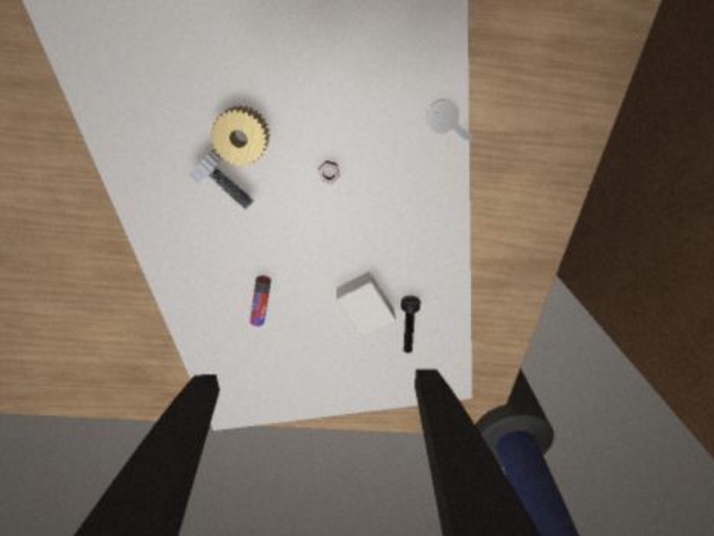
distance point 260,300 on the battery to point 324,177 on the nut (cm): 13
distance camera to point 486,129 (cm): 34.7
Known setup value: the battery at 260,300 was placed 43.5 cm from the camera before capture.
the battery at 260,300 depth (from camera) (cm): 43.5
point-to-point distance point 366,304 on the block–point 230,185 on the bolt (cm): 17.1
